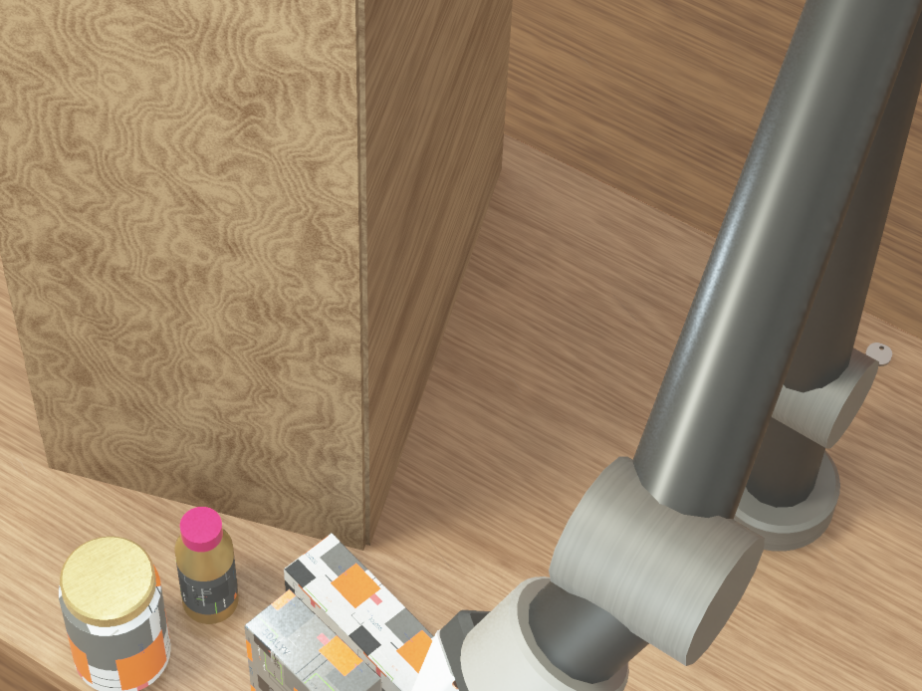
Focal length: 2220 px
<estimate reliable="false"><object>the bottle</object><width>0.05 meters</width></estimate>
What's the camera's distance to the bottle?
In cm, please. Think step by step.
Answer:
Real size ≈ 4.1 cm
Opposite edges: (177, 568), (234, 561)
Size in the image = √((234 - 177)² + (568 - 561)²) = 57 px
Distance from the camera = focal length · real size / size in the image = 2220 · 4.1 / 57 = 159.7 cm
